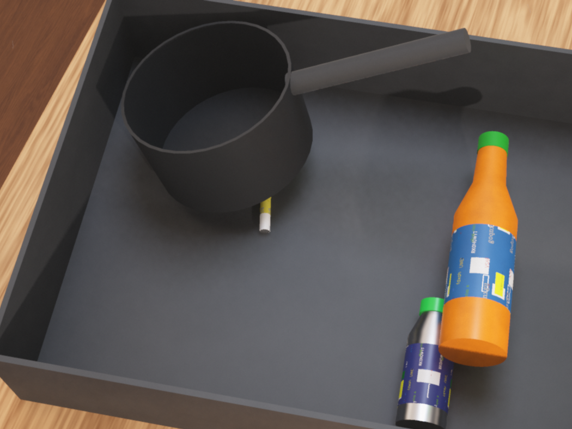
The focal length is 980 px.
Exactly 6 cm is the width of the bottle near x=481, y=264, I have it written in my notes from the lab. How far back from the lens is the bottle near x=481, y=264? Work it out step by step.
Actual size = 6.0 cm (as stated)
Endpoints: (450, 246), (514, 251)
Apparent size = √((514 − 450)² + (251 − 246)²) = 64 px
Depth = focal length × actual size / apparent size = 980 × 6.0 / 64 = 91.9 cm
